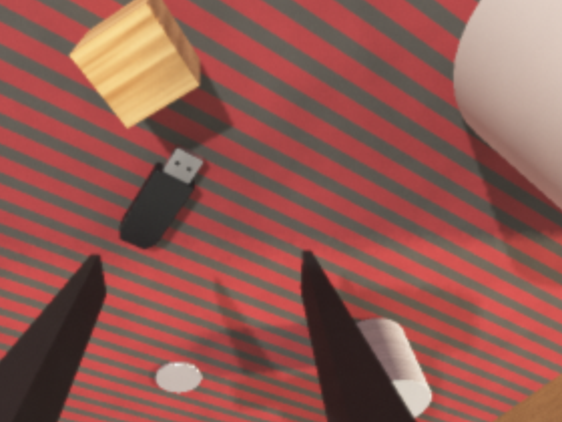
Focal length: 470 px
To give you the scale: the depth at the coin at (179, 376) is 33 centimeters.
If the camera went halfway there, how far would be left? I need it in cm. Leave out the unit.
16.5
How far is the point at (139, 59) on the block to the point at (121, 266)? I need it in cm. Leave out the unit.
13.9
